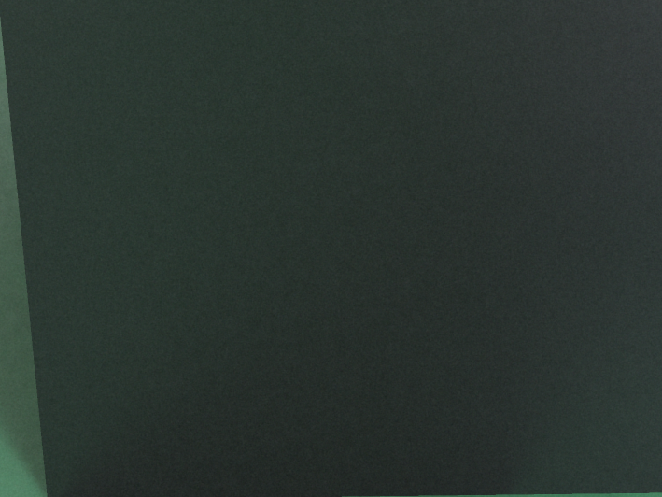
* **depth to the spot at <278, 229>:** 27 inches.
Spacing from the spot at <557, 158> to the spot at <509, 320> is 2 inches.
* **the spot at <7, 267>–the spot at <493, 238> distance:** 6 inches.
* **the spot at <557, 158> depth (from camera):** 24 inches.
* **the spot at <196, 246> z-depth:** 25 inches.
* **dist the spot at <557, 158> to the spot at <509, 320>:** 2 inches.
